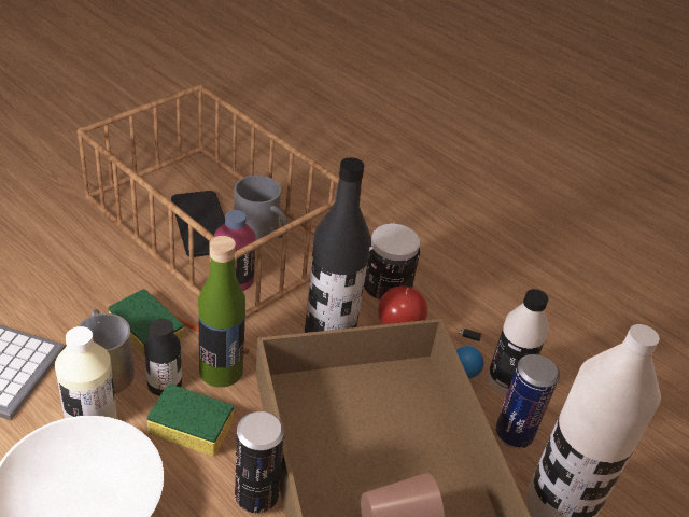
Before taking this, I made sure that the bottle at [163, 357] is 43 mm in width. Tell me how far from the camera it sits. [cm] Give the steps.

Real span ≈ 4.3 cm (from the question)
Endpoints: (146, 358), (180, 356)
Span in pixels = √((180 − 146)² + (358 − 356)²) = 34 px
Focal length ≈ 830 px
Distance = focal length × real span ÷ span in pixels = 830 × 4.3 ÷ 34 = 105.0 cm
